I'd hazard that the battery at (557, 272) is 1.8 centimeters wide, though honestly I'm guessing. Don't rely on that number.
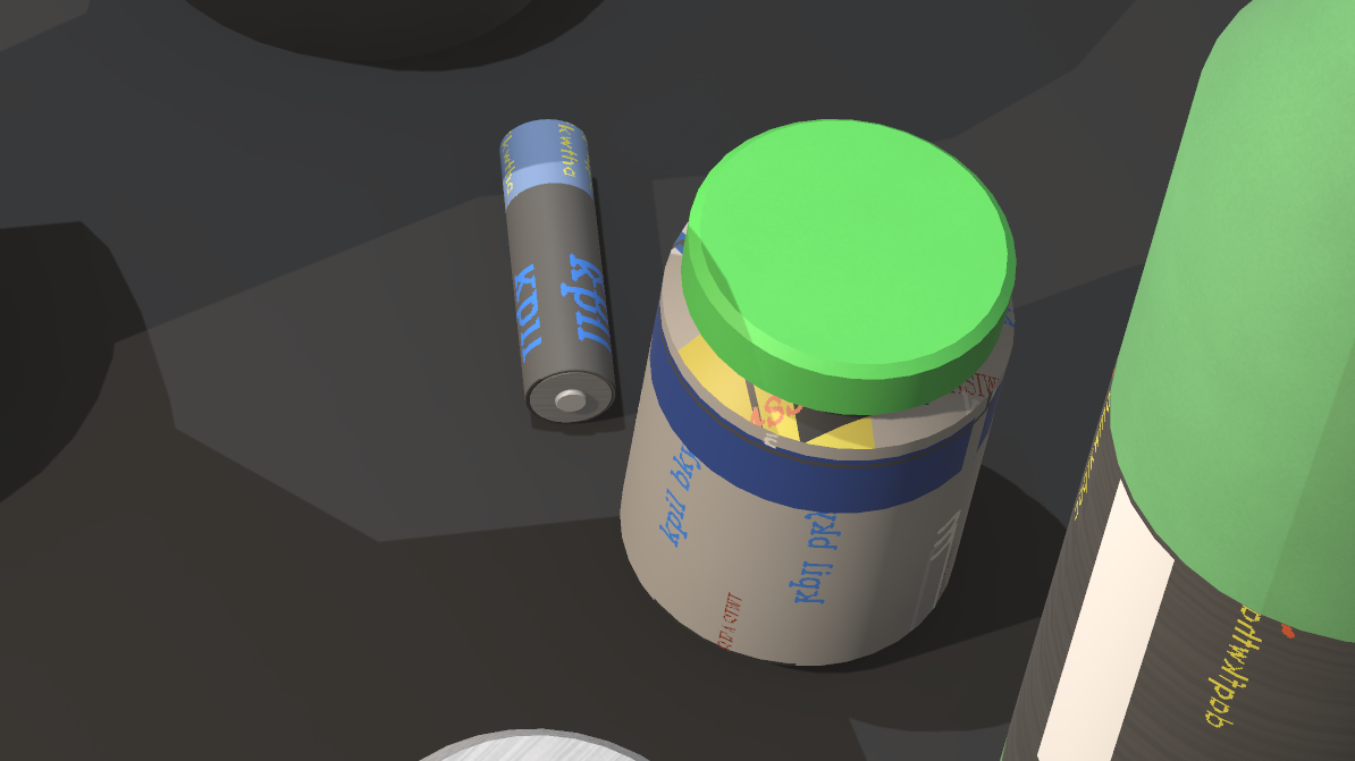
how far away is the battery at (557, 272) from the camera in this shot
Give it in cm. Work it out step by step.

Real size ≈ 1.8 cm
Edges: (512, 276), (600, 266)
Size in the image = sqrt((600 - 512)^2 + (276 - 266)^2) = 89 px
Focal length ≈ 6020 px
Distance = focal length * real size / size in the image = 6020 * 1.8 / 89 = 121.8 cm
